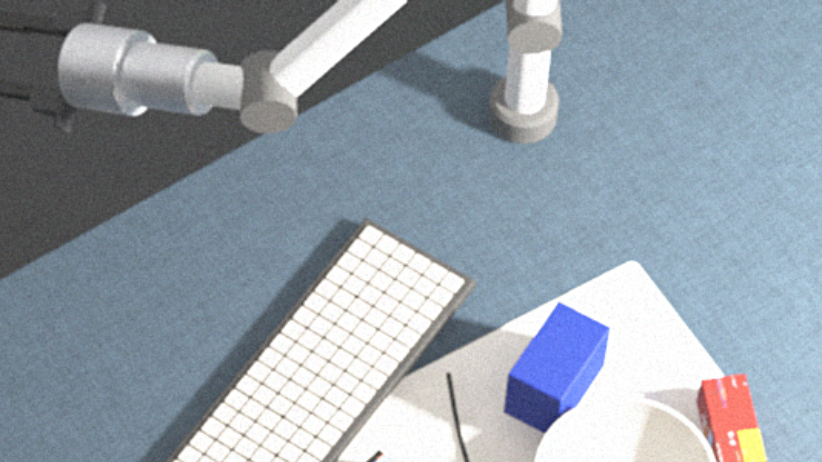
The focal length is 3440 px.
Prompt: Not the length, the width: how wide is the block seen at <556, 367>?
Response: approx. 0.07 m

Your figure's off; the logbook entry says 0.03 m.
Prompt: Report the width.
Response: 0.03 m

